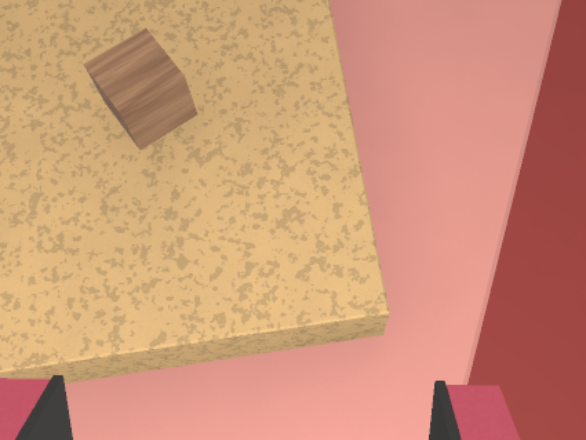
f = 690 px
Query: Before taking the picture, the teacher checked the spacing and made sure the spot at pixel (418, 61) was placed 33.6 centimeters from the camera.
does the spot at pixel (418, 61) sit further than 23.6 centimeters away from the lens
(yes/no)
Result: yes
